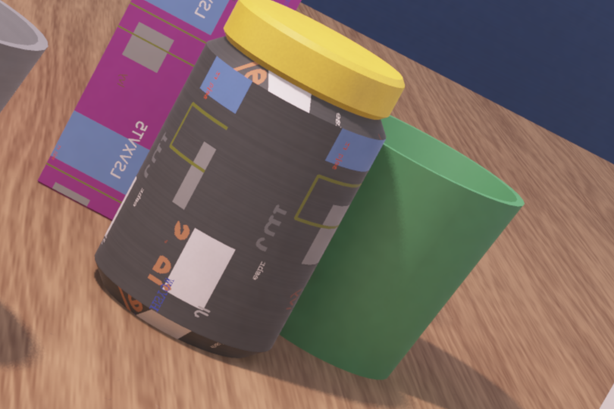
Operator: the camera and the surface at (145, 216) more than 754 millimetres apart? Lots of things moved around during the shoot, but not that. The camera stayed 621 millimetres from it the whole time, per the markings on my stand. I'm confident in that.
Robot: No.
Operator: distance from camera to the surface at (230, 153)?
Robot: 610 millimetres.
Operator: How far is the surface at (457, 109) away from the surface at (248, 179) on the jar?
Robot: 765 millimetres.
